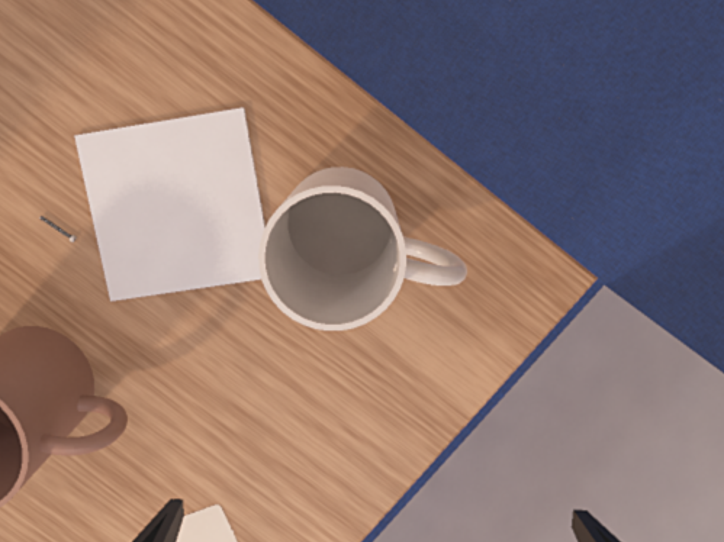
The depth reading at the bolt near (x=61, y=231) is 0.46 m.
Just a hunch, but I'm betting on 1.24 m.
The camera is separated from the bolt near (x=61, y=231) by 0.46 m.
